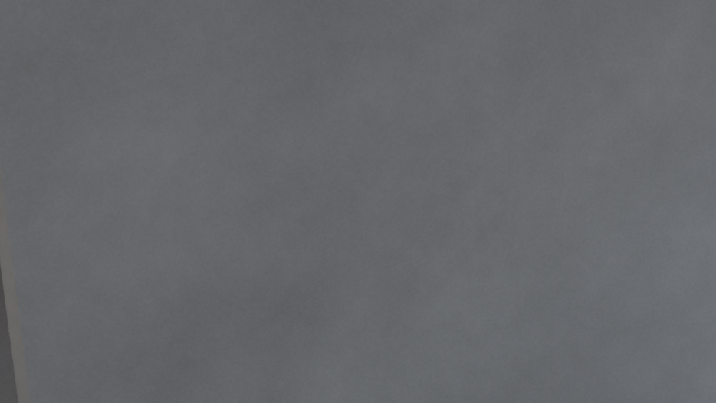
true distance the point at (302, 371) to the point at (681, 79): 121 millimetres.
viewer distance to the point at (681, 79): 482 millimetres.
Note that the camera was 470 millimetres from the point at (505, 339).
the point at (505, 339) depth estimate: 470 millimetres.
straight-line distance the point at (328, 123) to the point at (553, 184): 69 millimetres.
